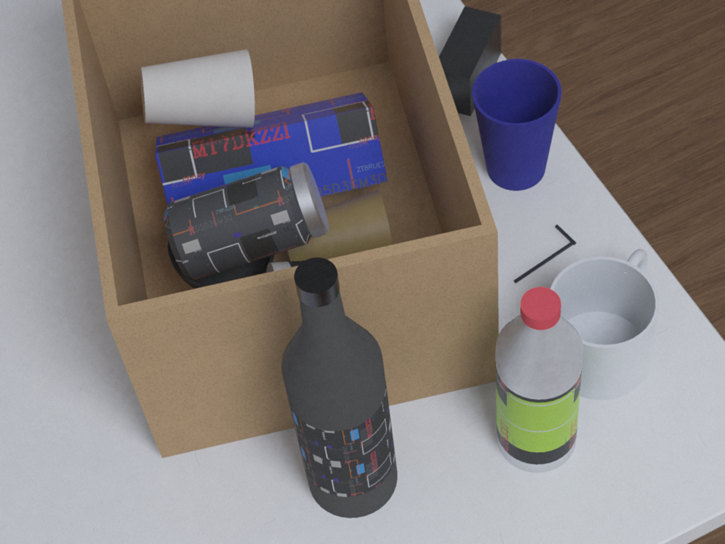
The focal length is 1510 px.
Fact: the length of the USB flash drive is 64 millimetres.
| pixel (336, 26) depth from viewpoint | 1480 millimetres. |
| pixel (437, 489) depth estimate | 1263 millimetres. |
